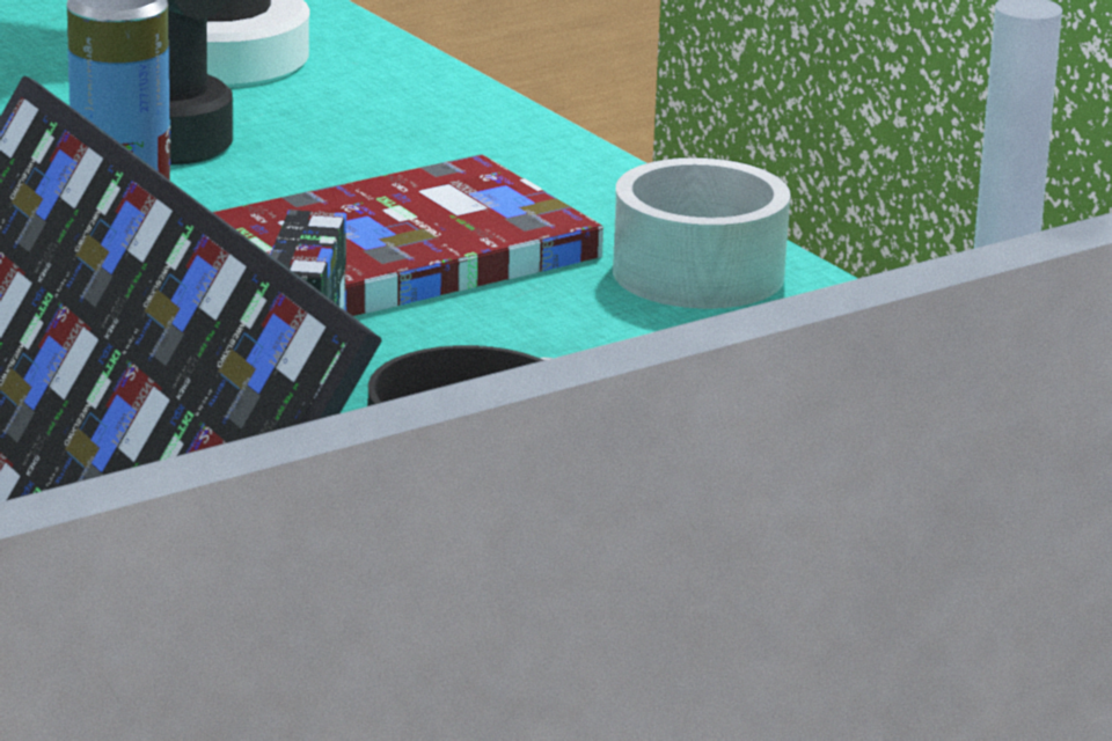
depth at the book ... 1.93 metres.
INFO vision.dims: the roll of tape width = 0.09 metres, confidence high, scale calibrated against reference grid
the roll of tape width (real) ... 0.09 metres.
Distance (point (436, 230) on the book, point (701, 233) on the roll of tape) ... 0.15 metres.
